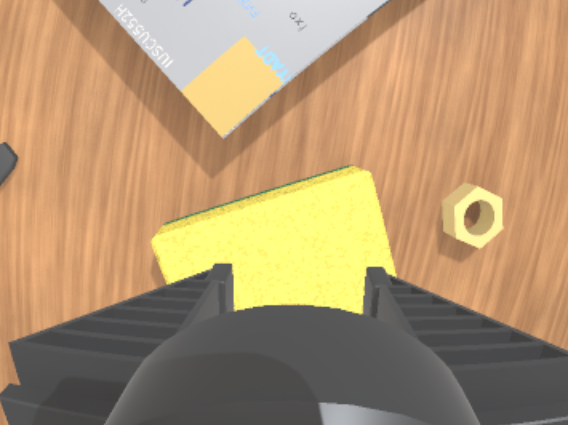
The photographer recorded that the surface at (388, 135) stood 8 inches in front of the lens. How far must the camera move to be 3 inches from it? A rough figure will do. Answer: 5 inches.
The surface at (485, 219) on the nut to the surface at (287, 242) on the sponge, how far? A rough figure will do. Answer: ~4 inches.
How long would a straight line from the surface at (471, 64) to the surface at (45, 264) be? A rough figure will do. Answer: ~9 inches.
